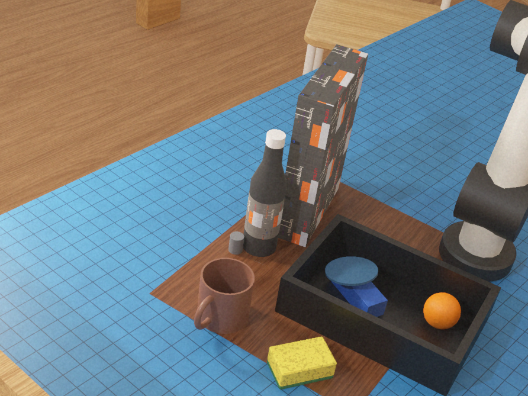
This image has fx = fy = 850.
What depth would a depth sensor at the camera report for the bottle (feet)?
4.5 feet

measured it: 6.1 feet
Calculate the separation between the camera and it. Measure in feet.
6.1 feet

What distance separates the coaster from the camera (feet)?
6.2 feet

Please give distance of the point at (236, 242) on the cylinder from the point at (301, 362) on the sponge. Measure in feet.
1.3 feet

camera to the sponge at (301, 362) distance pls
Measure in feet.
5.5 feet

